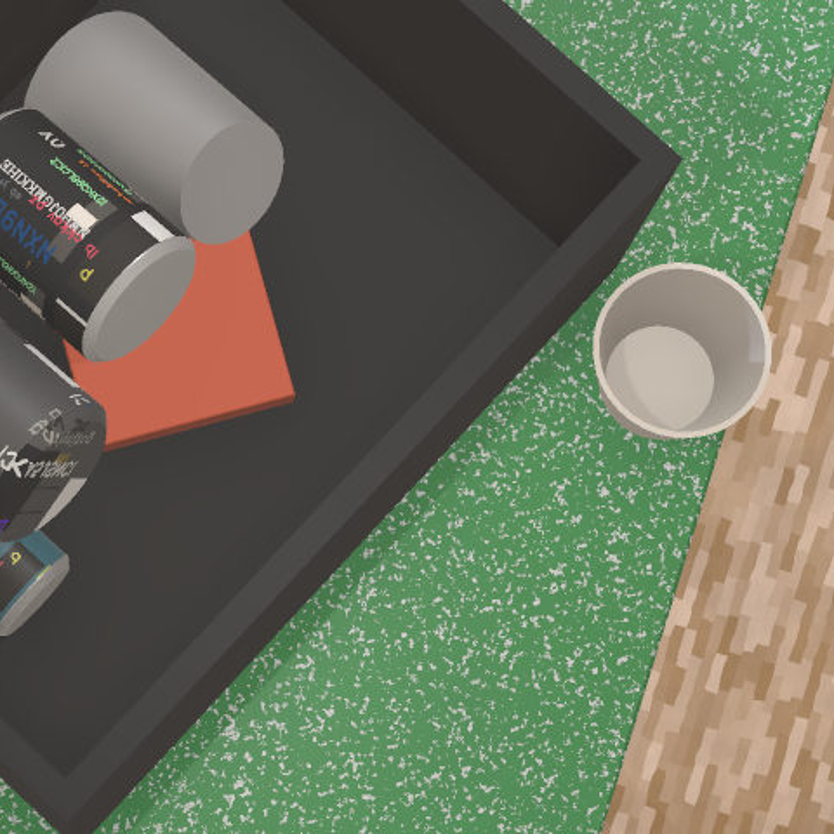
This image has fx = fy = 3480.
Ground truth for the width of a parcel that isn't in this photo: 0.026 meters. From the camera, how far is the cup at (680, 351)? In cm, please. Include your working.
Physical size ≈ 8.6 cm
Opposite edges: (593, 350), (770, 350)
Apparent size = 770 − 593 = 177 px
Depth = focal length × physical size ÷ apparent size = 3480 × 8.6 ÷ 177 = 169.1 cm
